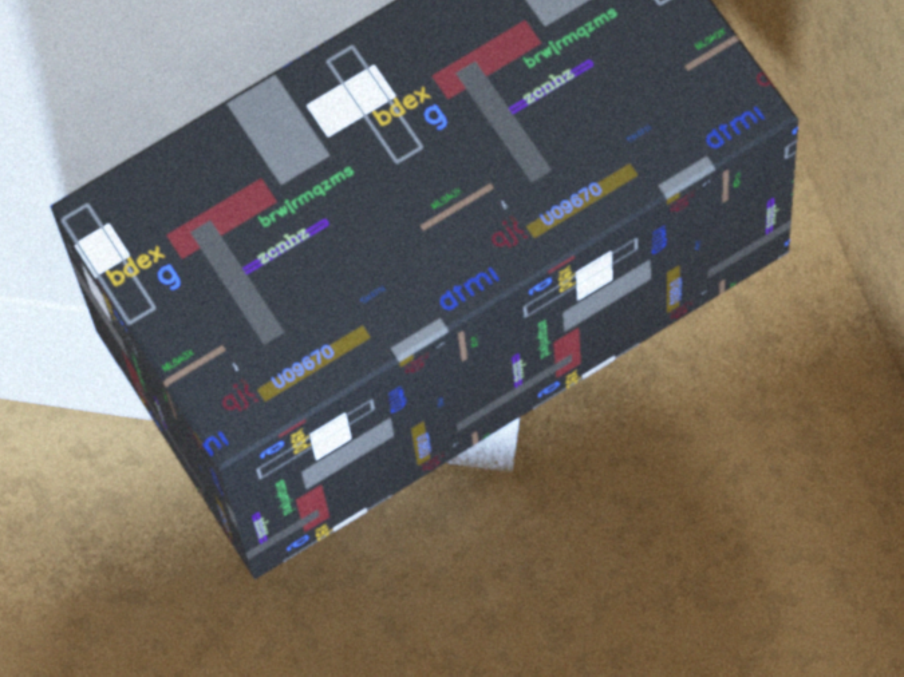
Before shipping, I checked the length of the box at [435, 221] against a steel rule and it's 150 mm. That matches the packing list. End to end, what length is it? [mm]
150
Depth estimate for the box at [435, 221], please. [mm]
855
